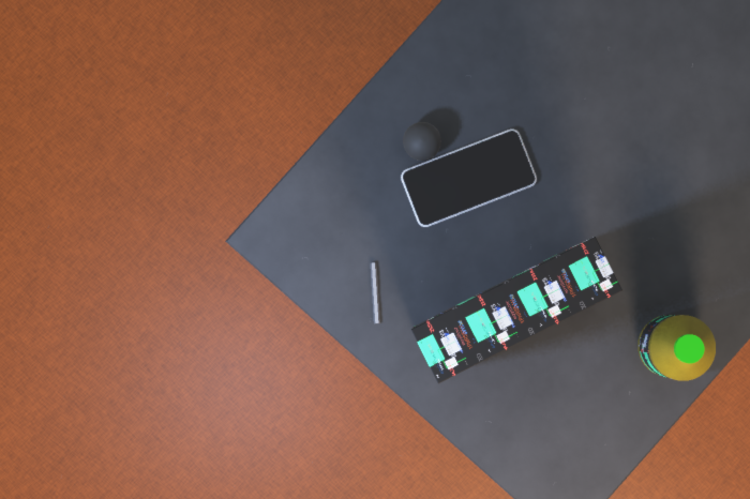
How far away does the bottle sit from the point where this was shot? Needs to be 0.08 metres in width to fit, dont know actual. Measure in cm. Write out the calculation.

Real size ≈ 6.8 cm
Edge pixels: (676, 315), (676, 379)
Size in the image = 379 − 315 = 64 px
Focal length ≈ 1780 px
Distance from the camera = focal length × real size ÷ size in the image = 1780 × 6.8 ÷ 64 = 189.1 cm
